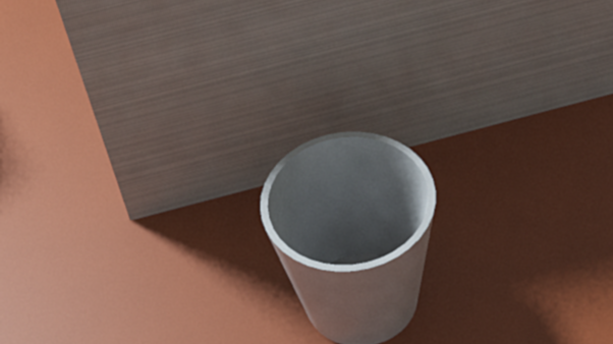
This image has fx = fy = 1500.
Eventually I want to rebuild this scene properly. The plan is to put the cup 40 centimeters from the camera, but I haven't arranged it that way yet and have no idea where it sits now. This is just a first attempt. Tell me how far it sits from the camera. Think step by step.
True size ≈ 7.1 cm
Edges: (286, 271), (434, 197)
Size in the image = √((434 - 286)² + (271 - 197)²) = 165 px
Distance = focal length × true size / size in the image = 1500 × 7.1 / 165 = 64.5 cm
